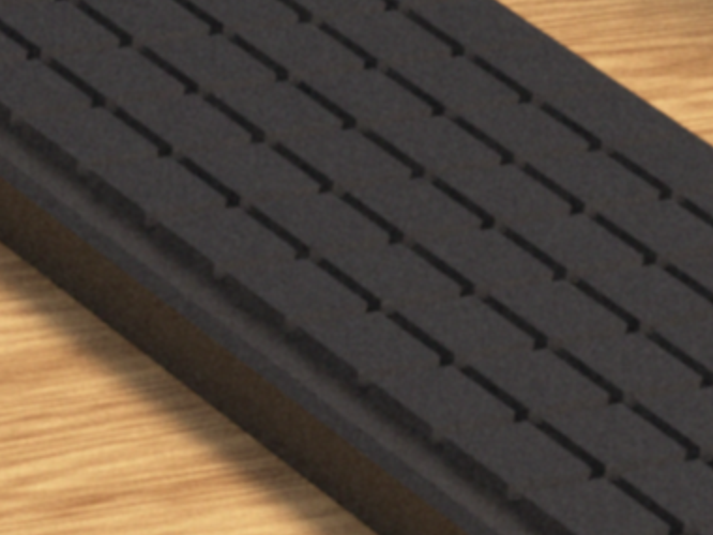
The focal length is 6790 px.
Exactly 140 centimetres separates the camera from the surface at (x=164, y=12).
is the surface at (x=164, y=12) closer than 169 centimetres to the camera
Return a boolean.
true
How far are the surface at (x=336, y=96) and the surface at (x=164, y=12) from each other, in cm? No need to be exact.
around 5 centimetres
